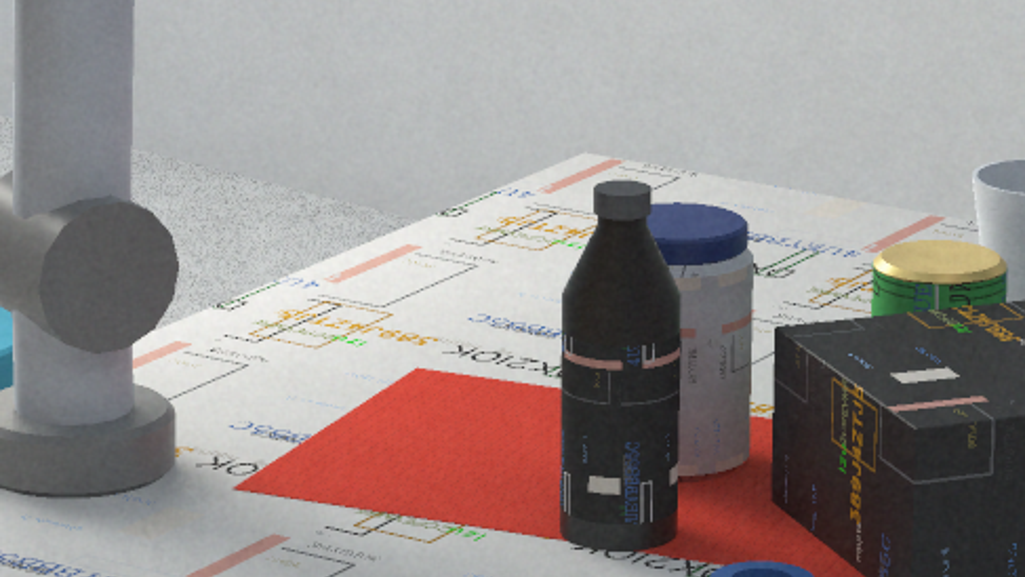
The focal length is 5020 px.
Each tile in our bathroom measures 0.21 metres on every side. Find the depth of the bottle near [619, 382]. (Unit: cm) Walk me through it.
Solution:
Physical span: about 19.4 cm
Edges: (618, 550), (623, 182)
Span in the image = sqrt((623 - 618)^2 + (550 - 182)^2) = 368 px
Depth = focal length * physical span / span in the image = 5020 * 19.4 / 368 = 264.6 cm
